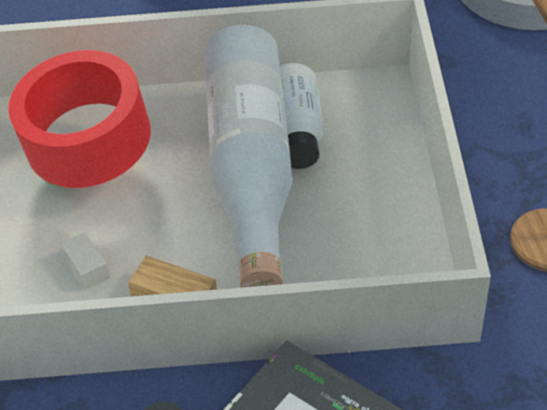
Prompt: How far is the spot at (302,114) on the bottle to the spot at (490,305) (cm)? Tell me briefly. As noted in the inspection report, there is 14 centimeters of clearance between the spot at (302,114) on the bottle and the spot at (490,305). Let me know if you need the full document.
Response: Straight-line distance, the spot at (302,114) on the bottle to the spot at (490,305): 14 centimeters.

